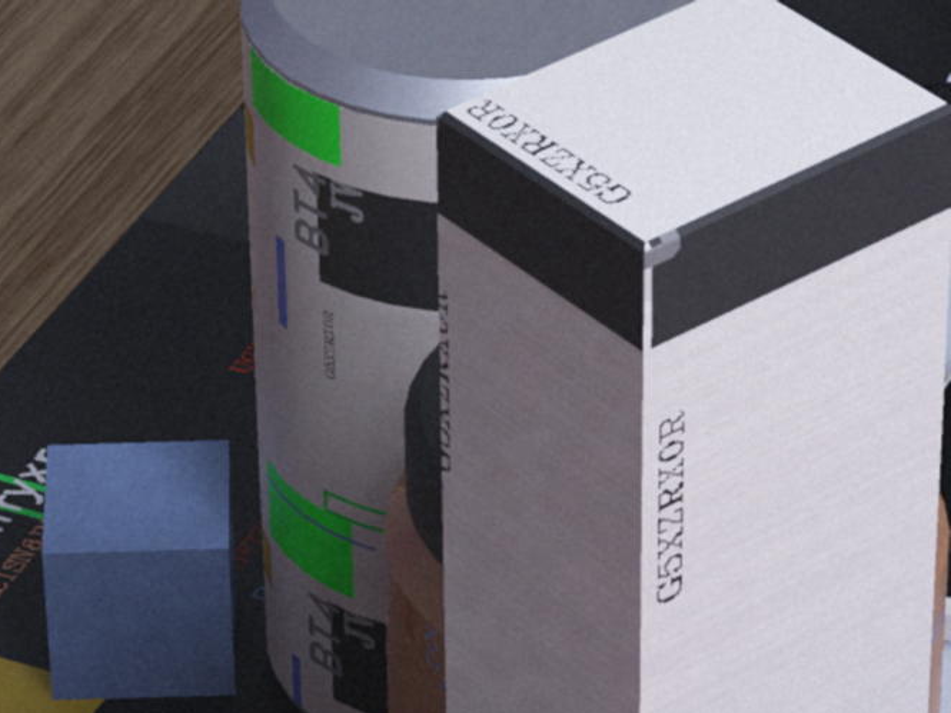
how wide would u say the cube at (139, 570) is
approx. 1.1in
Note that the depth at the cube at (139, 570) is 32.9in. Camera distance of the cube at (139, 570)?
32.9in
